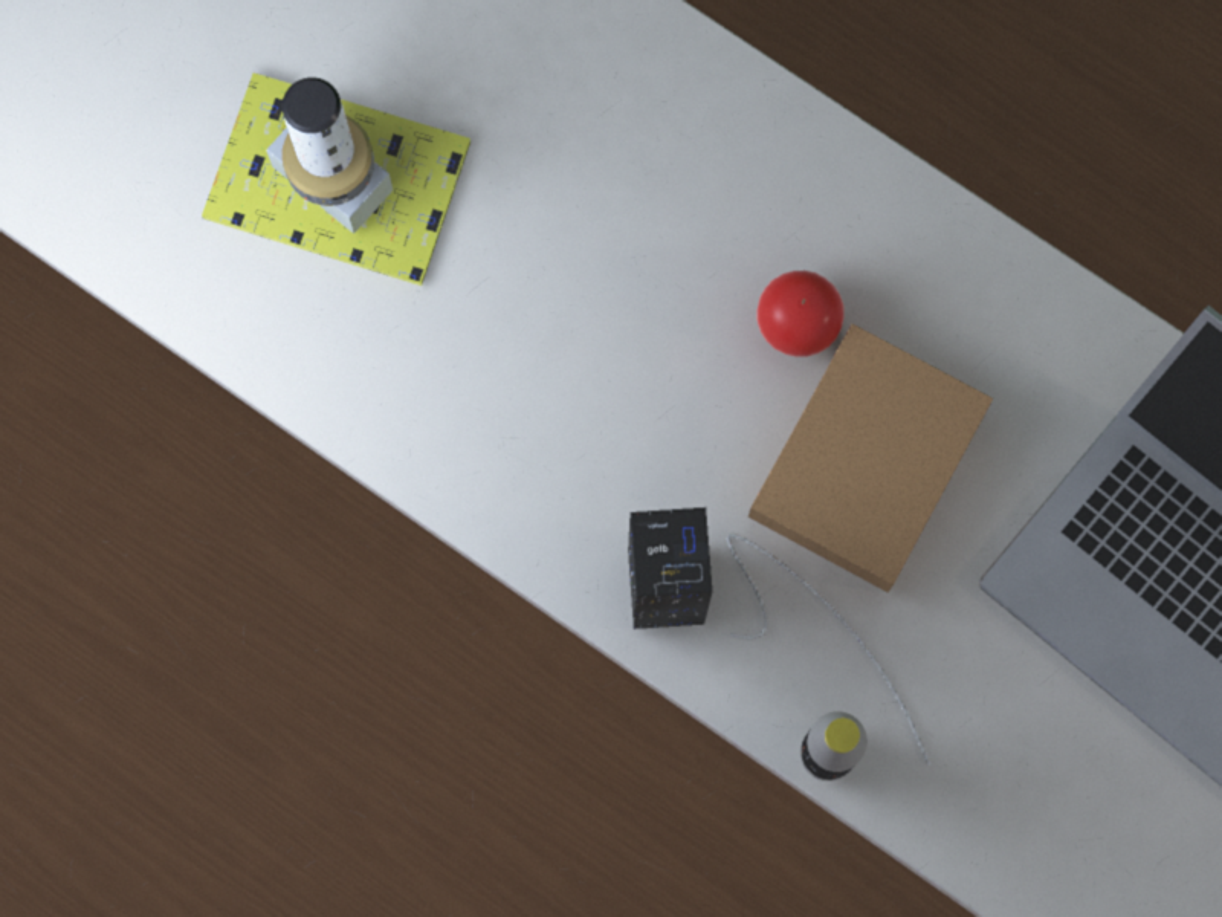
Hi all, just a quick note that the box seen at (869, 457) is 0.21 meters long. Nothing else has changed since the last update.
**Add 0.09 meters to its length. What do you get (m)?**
It works out to 0.3 meters.

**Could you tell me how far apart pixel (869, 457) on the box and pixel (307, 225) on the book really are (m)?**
I get 0.59 meters.

